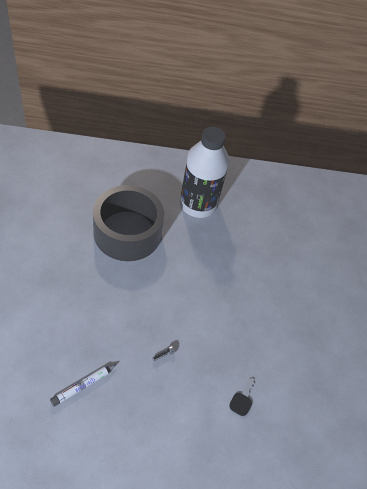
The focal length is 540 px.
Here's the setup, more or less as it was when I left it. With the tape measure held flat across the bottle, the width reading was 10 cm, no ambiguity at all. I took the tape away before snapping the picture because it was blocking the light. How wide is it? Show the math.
Real size ~ 10.0 cm, as given
There's nothing to calculate: the width is 10.0 cm.
